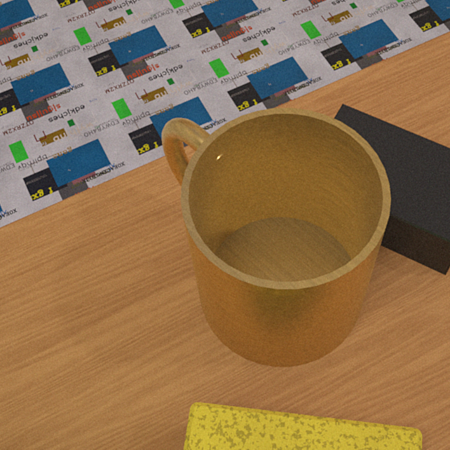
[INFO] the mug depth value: 38 cm.
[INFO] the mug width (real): 8 cm.
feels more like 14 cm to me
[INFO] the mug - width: 8 cm.
